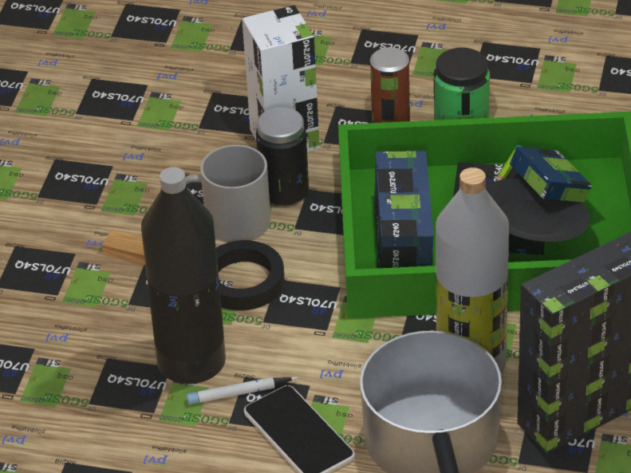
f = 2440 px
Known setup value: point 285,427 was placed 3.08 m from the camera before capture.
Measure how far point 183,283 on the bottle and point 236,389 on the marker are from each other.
Straight line: 0.18 m.
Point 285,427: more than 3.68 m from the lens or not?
No
